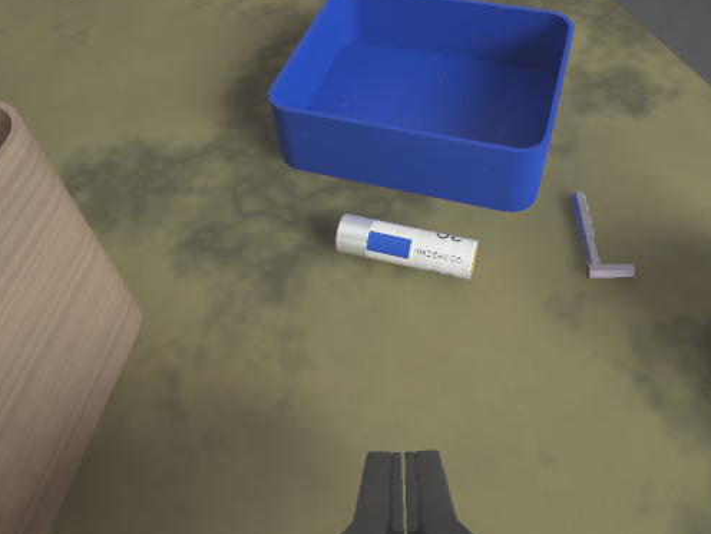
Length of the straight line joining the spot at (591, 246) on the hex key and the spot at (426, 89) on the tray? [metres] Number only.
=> 0.109
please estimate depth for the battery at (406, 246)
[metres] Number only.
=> 0.223
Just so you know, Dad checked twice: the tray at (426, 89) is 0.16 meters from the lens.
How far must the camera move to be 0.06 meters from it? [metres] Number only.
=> 0.1
